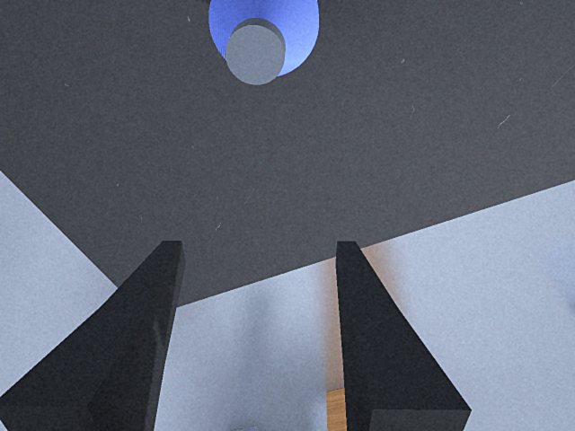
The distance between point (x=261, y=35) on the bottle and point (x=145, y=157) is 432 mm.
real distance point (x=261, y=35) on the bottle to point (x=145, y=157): 432 mm
